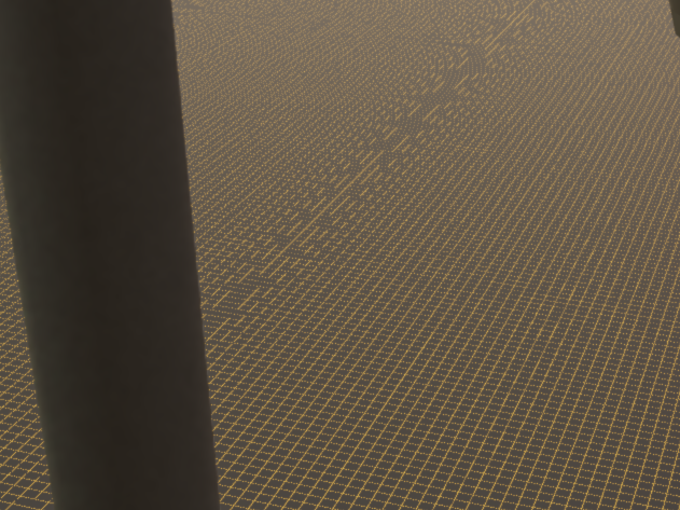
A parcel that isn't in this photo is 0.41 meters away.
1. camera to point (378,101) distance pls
2.121 meters
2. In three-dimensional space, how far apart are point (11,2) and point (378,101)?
1.676 meters
